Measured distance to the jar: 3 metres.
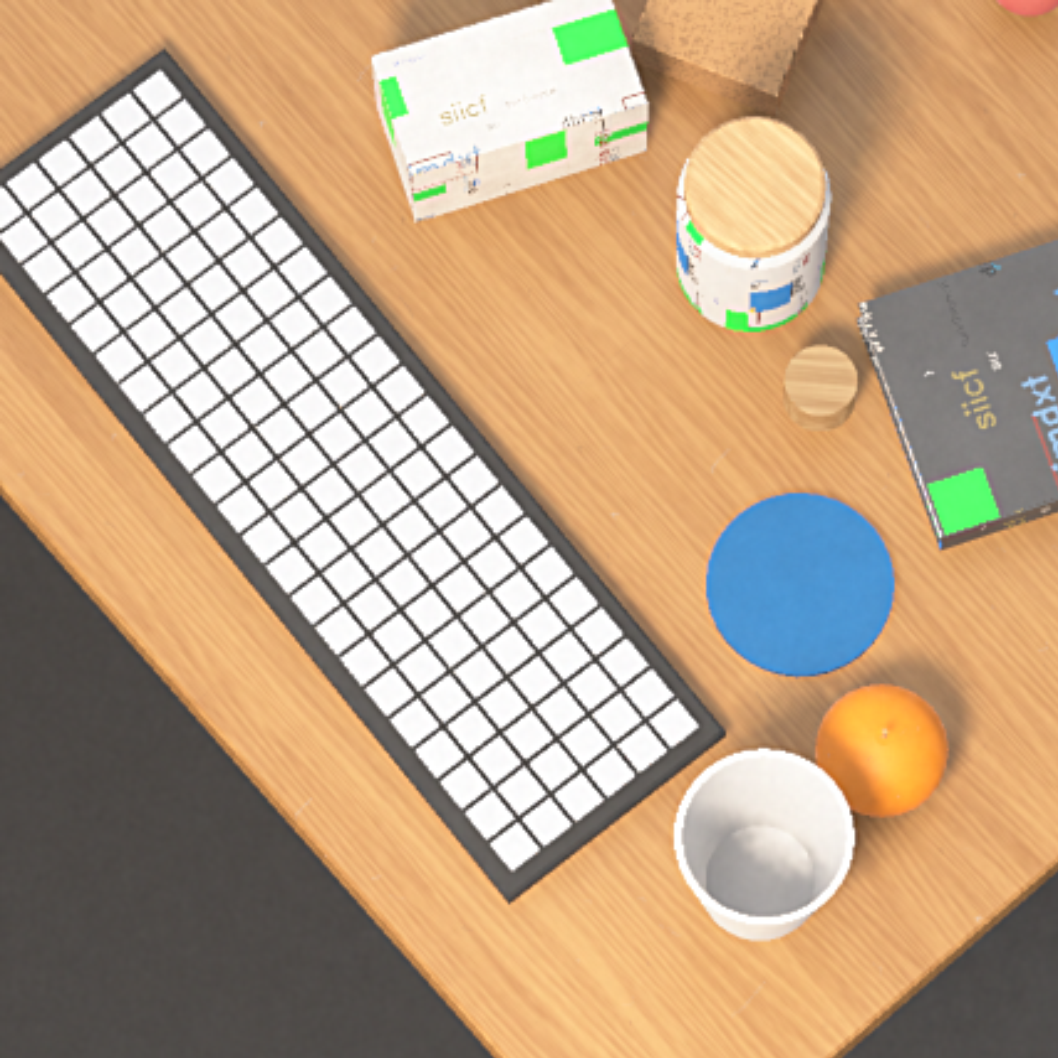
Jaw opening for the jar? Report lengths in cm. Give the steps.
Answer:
Distance from the camera = 300.0 cm (given)
Edge pixels: (677, 224), (826, 224)
Span in the image = 826 - 677 = 149 px
Focal length ≈ 6270 px
Physical span = distance from the camera * span in the image / focal length = 300.0 * 149 / 6270 = 7.1 cm
